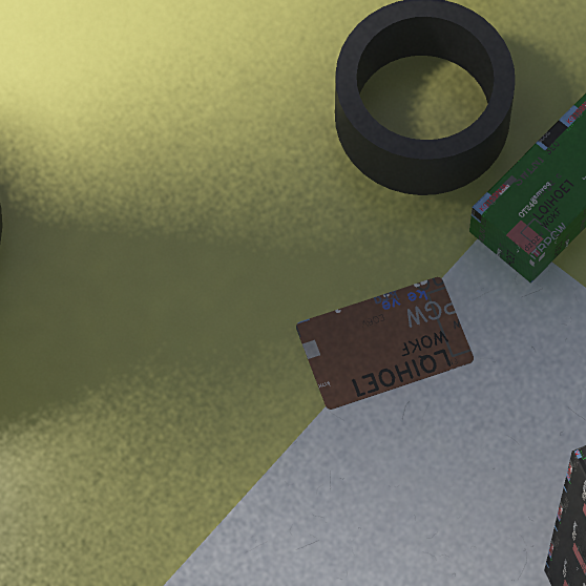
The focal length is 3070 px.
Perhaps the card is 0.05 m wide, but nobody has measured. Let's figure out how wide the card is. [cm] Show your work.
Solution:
Depth: about 168.2 cm
Opposite edges: (370, 298), (399, 387)
Size in the image = sqrt((399 - 370)^2 + (387 - 298)^2) = 94 px
Real size = depth * size in the image / focal length = 168.2 * 94 / 3070 = 5.2 cm
